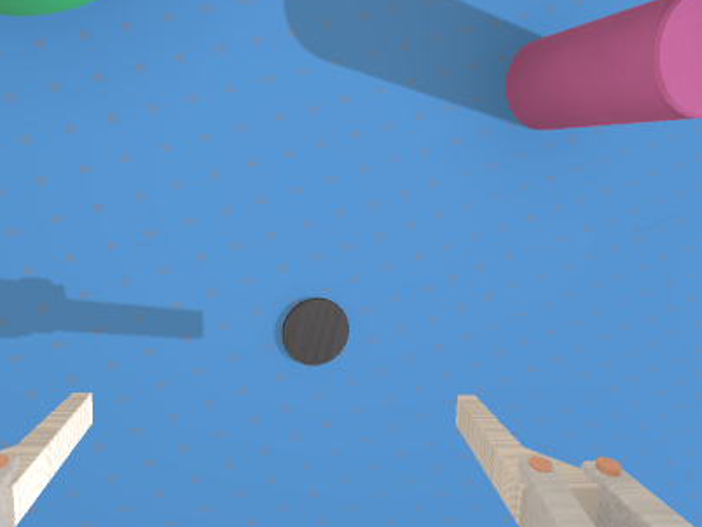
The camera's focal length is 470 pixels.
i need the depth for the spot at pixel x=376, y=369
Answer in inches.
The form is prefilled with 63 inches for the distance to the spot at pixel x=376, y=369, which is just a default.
about 7 inches

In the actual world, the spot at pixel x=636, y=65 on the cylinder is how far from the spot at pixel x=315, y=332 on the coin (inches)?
about 5 inches

